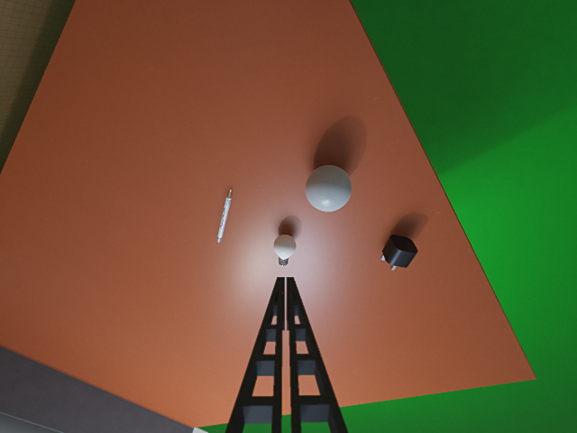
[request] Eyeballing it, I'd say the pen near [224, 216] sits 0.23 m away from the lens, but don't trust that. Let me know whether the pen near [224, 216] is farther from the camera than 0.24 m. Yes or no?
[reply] Yes.
